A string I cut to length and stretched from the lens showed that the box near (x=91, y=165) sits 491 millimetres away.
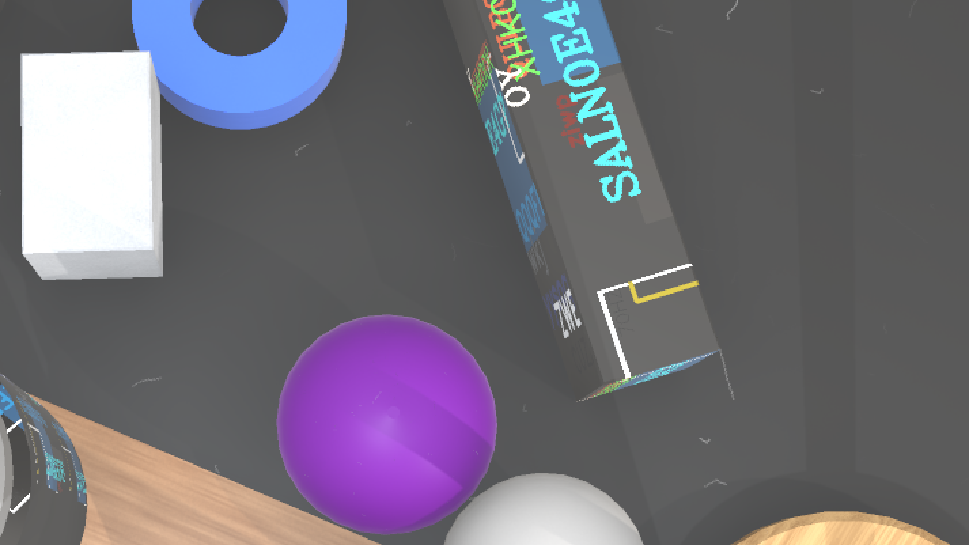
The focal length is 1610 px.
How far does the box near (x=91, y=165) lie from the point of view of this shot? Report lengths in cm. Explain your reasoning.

Depth = 49.1 cm (given)
There's nothing to calculate: the depth is 49.1 cm.
